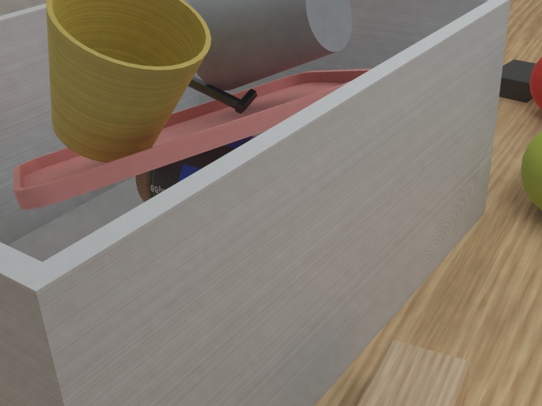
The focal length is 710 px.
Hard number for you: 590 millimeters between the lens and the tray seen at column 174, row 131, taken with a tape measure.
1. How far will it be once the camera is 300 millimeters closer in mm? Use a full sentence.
Going by the figure you gave, it's 290 millimeters.
